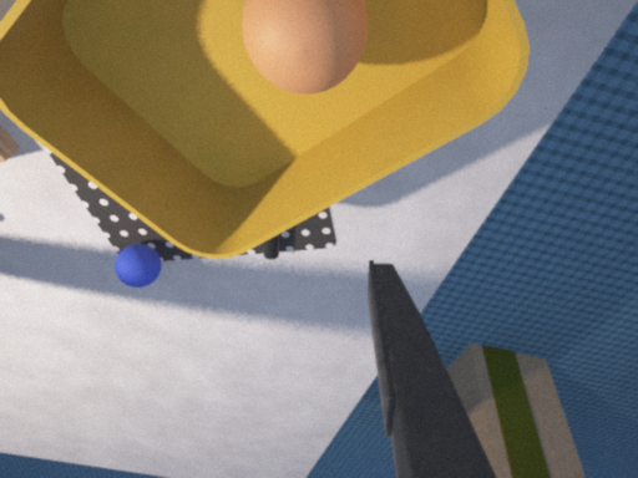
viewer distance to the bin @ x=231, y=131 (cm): 32.5
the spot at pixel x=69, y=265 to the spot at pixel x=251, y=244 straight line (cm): 25.6
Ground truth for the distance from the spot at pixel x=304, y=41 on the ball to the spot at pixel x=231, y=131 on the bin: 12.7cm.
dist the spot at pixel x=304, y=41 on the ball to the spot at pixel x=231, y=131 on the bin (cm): 12.7
